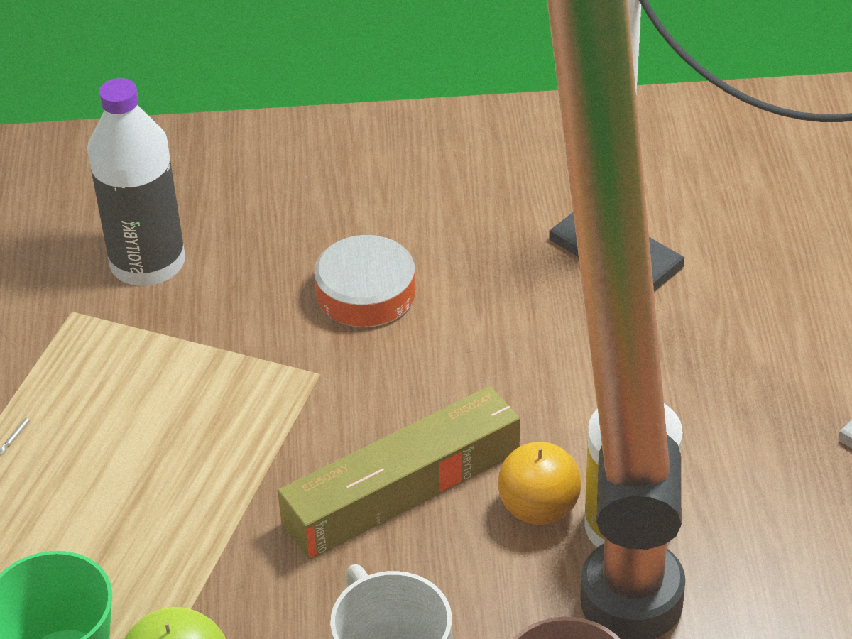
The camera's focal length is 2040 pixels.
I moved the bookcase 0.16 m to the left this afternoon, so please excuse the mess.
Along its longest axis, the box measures 0.2 m.
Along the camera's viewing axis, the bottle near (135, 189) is 1.69 m out.
